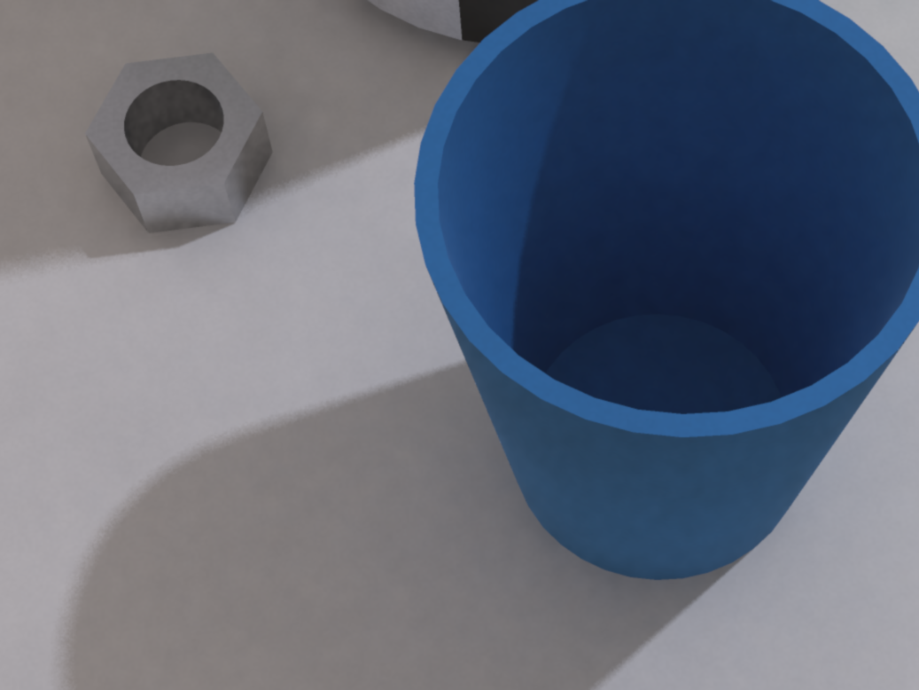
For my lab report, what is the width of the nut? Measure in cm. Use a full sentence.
The width across the nut works out to 2.9 cm.
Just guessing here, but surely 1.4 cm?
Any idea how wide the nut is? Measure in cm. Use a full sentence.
The nut has a width of 2.9 cm.
